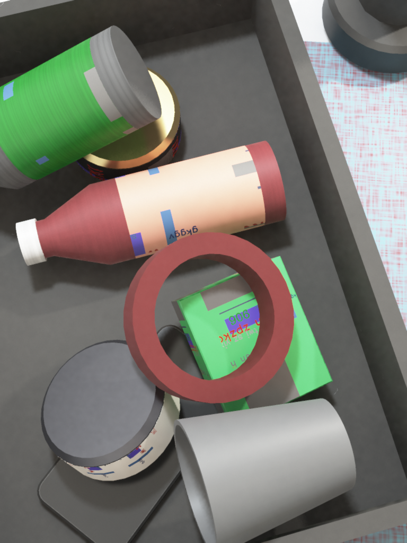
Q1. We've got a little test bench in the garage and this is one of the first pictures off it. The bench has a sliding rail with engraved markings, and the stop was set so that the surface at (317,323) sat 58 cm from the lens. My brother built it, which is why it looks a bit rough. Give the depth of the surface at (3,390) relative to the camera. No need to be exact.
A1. 57 cm.

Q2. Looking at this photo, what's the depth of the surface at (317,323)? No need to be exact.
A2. Using the given value, 58 cm.

